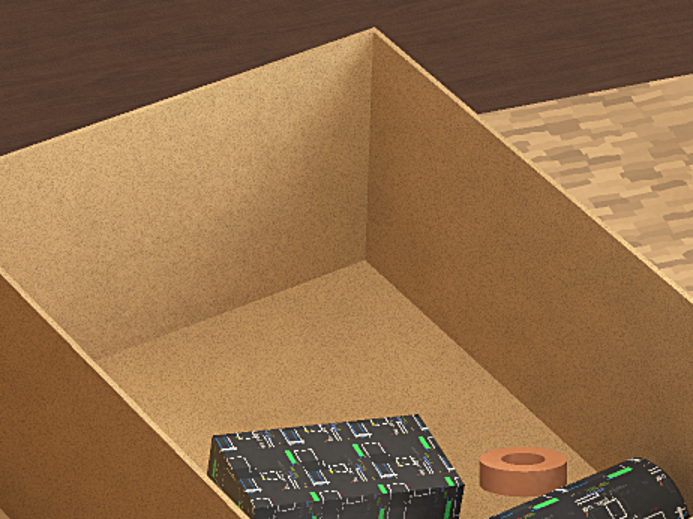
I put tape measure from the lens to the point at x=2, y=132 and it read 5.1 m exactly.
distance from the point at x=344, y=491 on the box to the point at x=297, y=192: 0.36 m.
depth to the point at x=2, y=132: 5.1 m.
